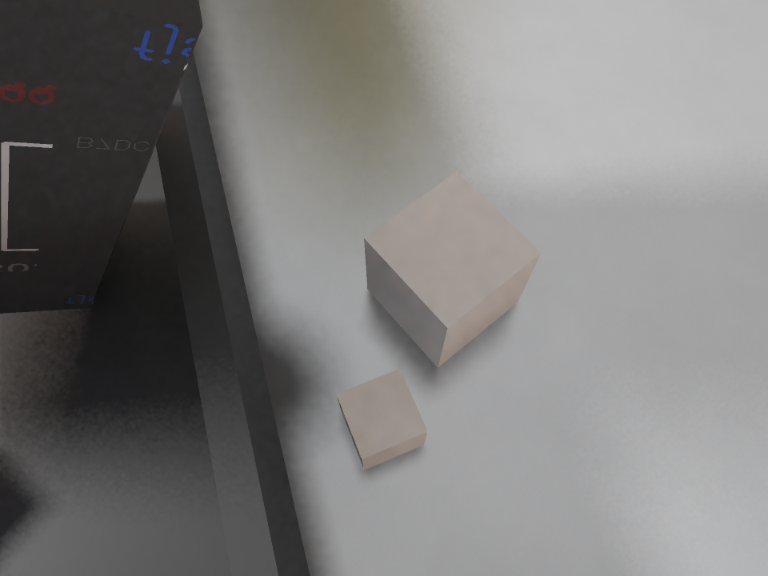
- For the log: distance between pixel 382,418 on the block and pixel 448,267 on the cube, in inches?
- About 2.4 inches.
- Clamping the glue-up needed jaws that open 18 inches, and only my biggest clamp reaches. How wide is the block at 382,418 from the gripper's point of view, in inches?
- About 1 inch.
